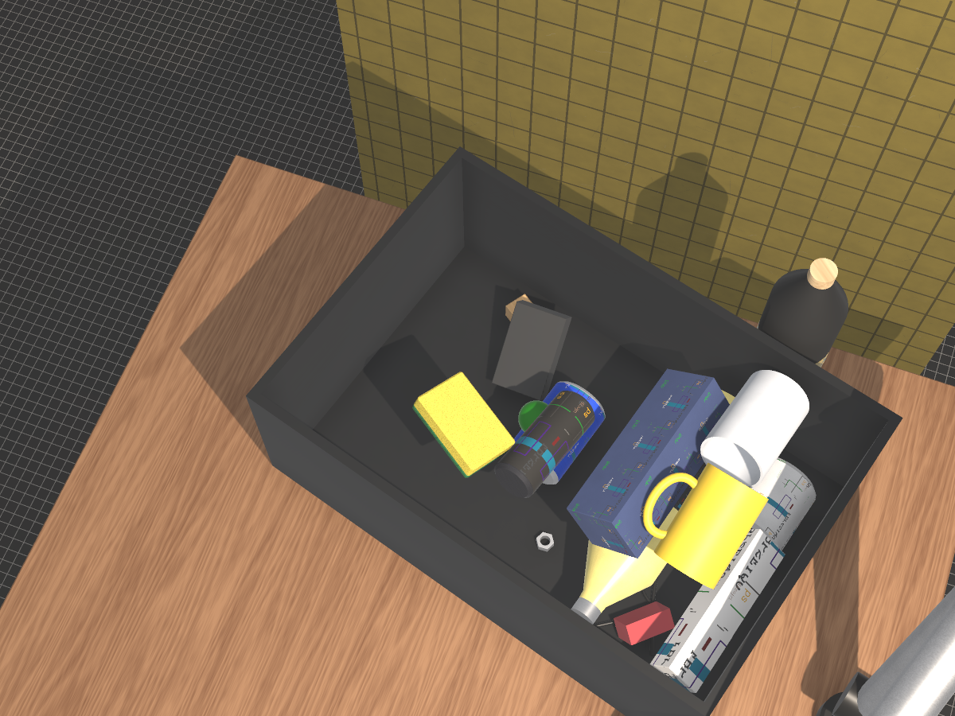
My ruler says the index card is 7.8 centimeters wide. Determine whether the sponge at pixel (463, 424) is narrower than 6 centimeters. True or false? False
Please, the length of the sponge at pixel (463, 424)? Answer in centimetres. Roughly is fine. Roughly 11 centimeters
